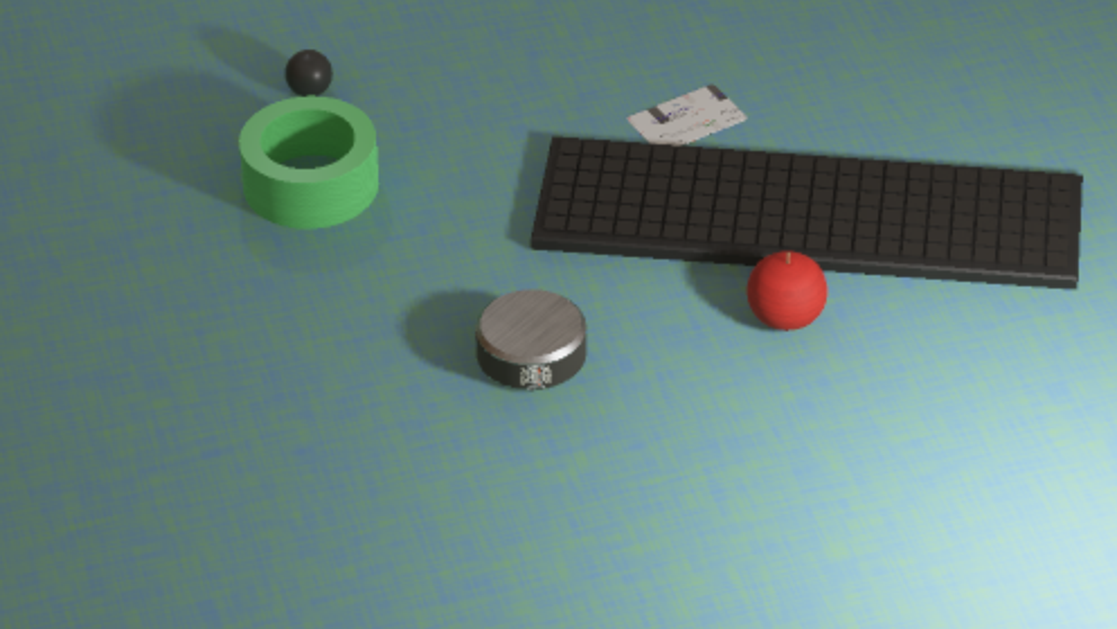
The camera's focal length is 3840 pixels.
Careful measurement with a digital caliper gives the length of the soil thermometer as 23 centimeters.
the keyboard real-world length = 43 centimeters
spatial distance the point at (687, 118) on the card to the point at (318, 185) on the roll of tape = 33 centimeters
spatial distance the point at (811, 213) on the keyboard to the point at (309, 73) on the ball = 44 centimeters
